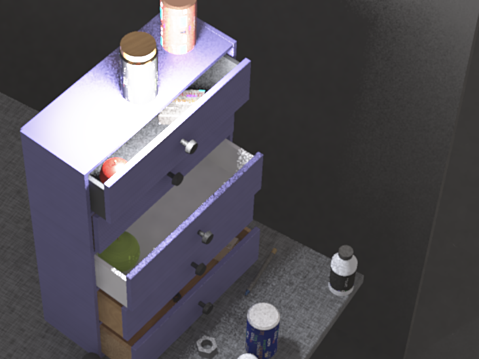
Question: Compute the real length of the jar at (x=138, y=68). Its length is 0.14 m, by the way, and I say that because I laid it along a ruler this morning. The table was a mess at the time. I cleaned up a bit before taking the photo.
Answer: 0.14 m

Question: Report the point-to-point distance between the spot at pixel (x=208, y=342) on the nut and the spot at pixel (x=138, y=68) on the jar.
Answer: ~0.75 m

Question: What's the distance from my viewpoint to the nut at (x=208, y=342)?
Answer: ~3.25 m

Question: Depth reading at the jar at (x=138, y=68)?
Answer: ~2.75 m

